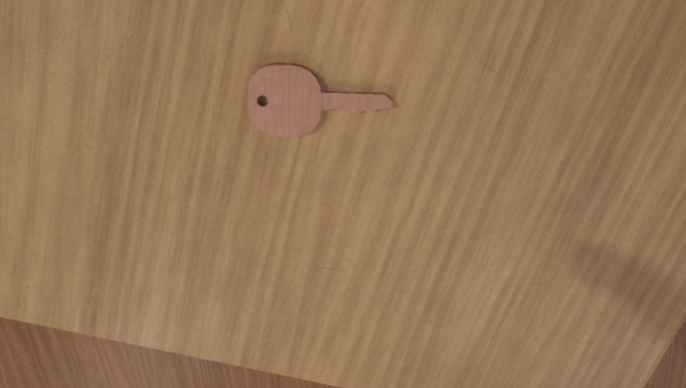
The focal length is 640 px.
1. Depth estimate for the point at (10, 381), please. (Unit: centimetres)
28.8 cm
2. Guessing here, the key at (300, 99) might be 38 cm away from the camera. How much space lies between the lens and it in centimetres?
22.8 cm
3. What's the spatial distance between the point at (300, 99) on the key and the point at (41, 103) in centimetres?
9.3 cm
